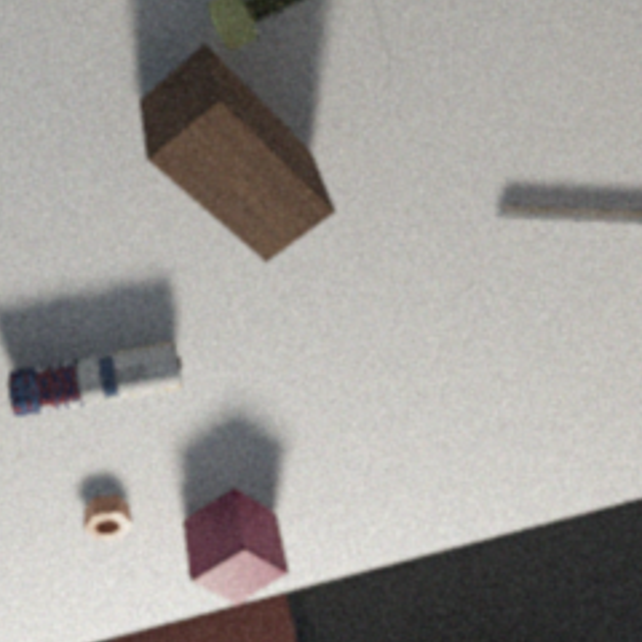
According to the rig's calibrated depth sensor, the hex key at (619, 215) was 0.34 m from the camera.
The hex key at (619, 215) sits 0.34 m from the camera.
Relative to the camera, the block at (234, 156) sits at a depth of 0.246 m.
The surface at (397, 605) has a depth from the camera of 2.147 m.
